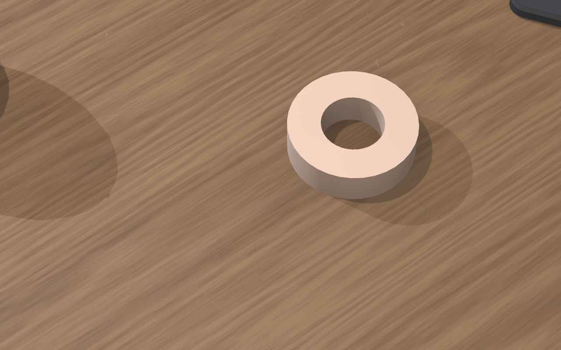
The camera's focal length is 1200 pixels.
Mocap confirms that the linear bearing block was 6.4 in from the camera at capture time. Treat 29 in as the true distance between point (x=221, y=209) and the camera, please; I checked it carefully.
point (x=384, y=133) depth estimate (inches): 29.1
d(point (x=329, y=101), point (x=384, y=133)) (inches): 1.6
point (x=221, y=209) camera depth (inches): 29
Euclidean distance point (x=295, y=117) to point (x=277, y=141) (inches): 1
